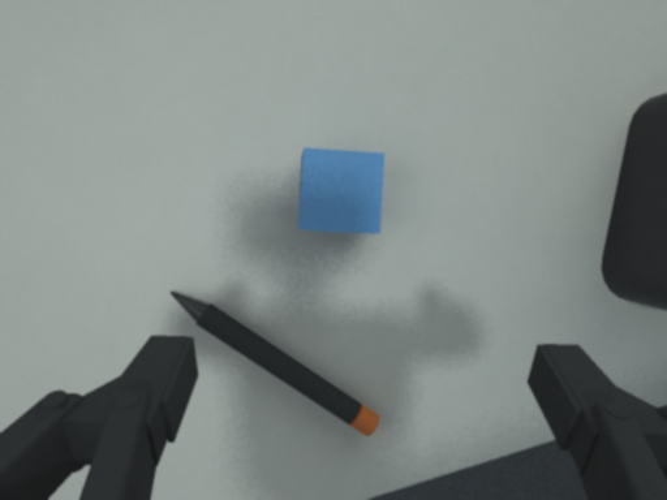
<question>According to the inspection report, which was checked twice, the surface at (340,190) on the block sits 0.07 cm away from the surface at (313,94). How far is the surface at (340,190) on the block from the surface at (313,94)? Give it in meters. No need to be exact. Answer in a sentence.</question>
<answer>About 0.07 m, going by the photo. Is 0.07 cm a typo?</answer>
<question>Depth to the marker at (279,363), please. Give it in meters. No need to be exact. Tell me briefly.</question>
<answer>That's 0.26 m.</answer>
